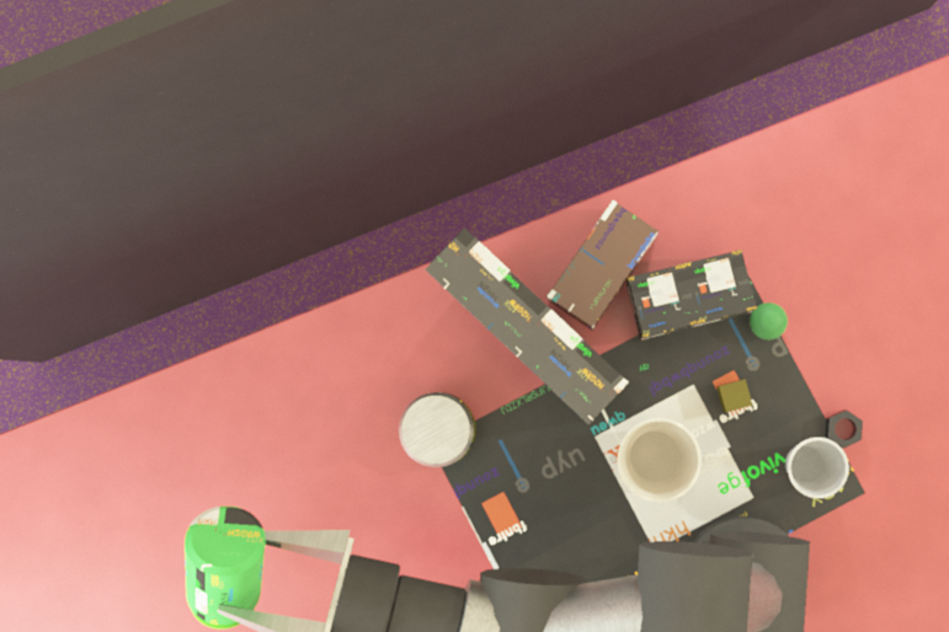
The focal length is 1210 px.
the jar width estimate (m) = 0.066
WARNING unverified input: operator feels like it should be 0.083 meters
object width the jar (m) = 0.066
